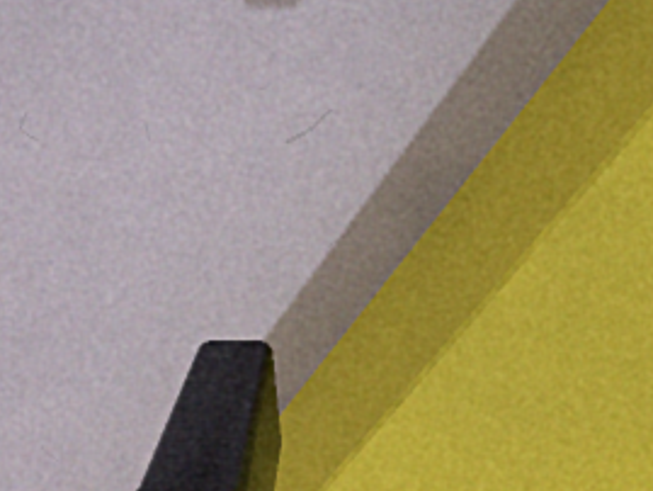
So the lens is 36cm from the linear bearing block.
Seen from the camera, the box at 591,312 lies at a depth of 14cm.
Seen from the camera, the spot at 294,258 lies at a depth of 19cm.
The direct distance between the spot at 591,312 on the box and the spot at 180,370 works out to 9cm.
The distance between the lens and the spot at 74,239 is 19cm.
